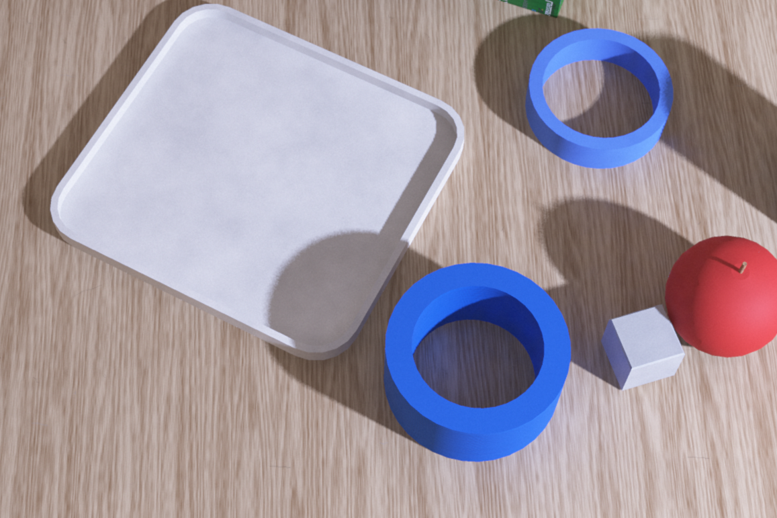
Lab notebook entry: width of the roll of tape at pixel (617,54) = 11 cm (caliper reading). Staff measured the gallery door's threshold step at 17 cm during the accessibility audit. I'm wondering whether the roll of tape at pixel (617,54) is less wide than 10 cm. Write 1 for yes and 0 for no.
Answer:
0
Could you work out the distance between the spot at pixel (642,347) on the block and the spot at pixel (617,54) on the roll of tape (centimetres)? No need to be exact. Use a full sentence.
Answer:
Measured point to point, the spot at pixel (642,347) on the block and the spot at pixel (617,54) on the roll of tape are 26 cm apart.
